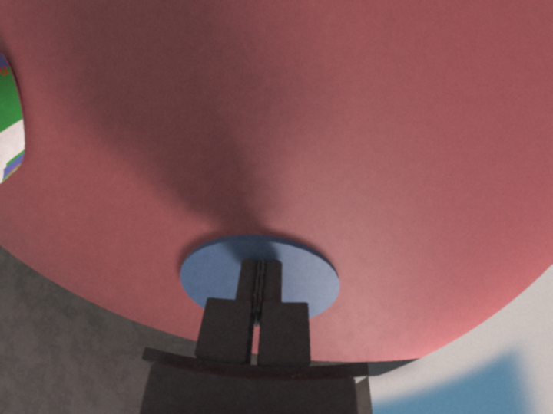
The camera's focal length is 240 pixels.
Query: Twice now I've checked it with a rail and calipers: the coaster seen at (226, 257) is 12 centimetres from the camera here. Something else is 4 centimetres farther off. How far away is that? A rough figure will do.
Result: 16 centimetres.
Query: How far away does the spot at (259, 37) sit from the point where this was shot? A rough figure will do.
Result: 6 centimetres.
